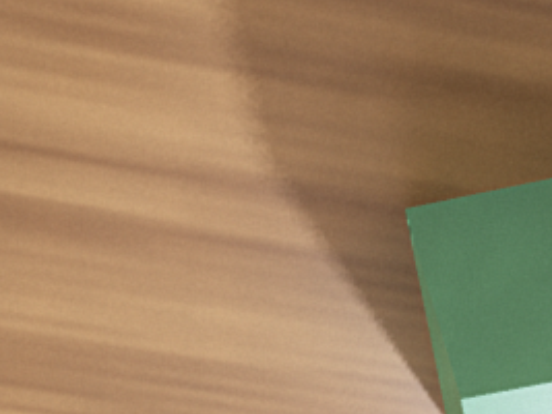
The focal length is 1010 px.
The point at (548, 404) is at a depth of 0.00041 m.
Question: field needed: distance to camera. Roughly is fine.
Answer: That 0.00041 m doesn't fit this picture. I'd estimate 0.12 m.

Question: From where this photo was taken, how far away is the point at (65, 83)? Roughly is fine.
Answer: Depth: 0.15 m.

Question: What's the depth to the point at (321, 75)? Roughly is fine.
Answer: The camera is 0.15 m from the point at (321, 75).

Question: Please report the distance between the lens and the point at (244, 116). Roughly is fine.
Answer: The depth is 0.15 m.

